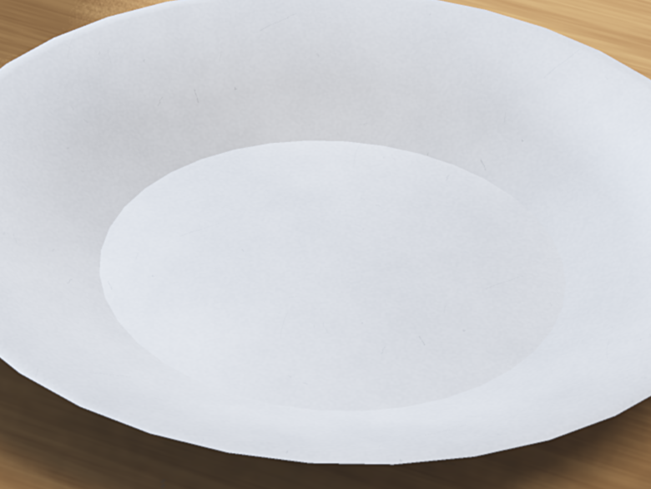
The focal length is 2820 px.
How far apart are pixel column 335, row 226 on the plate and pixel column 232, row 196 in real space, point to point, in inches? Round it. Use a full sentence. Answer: The vector from pixel column 335, row 226 on the plate to pixel column 232, row 196 has a length of 1 inch.
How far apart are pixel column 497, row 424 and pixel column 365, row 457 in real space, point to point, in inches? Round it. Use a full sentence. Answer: In the real scene, pixel column 497, row 424 and pixel column 365, row 457 are separated by 1 inch, point to point.
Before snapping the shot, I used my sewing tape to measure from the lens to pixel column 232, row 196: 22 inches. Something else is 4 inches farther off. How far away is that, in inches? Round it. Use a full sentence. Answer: It works out to 26 inches.
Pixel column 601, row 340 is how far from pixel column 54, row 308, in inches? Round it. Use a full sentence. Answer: A string stretched from pixel column 54, row 308 to pixel column 601, row 340 would measure 4 inches.
